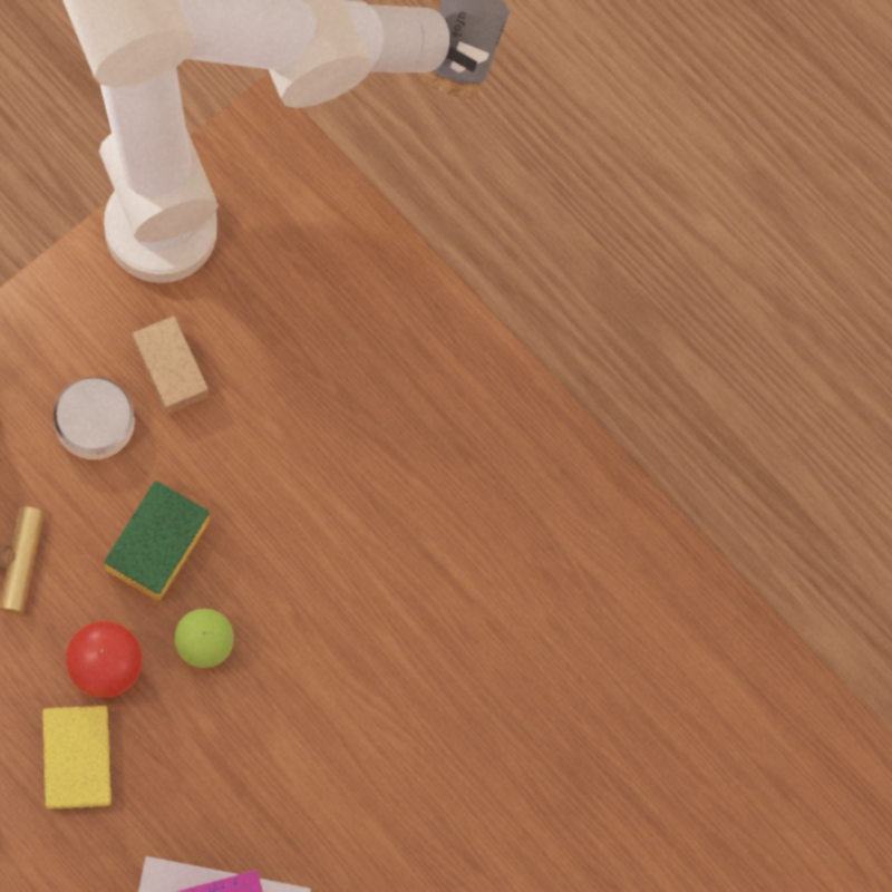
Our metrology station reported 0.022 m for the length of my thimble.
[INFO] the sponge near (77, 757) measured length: 0.1 m
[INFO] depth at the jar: 2.41 m
